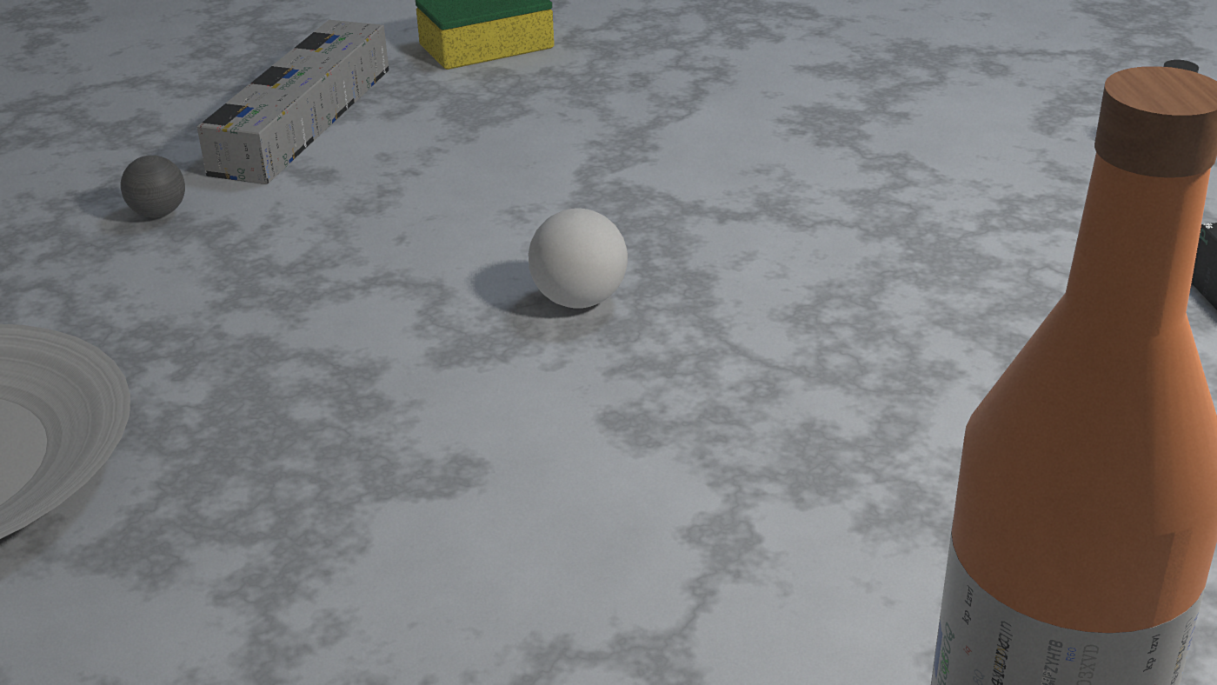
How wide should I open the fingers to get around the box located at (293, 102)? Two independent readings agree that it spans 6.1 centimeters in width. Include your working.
True size ≈ 6.1 cm (from the question)
There's nothing to calculate: the width is 6.1 cm.
